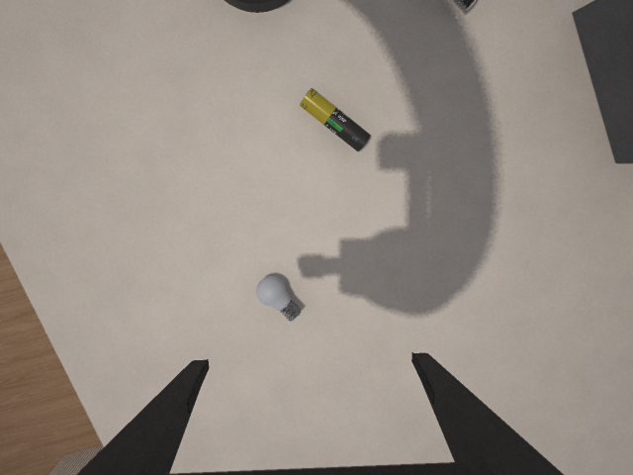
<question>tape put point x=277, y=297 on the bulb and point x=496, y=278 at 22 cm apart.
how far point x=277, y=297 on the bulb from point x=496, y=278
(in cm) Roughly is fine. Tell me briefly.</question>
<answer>From what you told me, 22 cm.</answer>
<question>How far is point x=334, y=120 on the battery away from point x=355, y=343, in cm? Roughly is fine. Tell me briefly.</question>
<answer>Straight line: 22 cm.</answer>
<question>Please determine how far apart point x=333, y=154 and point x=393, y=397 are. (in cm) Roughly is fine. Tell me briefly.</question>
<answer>I get 26 cm.</answer>
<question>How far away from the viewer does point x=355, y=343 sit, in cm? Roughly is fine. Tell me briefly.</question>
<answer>The camera is 36 cm from point x=355, y=343.</answer>
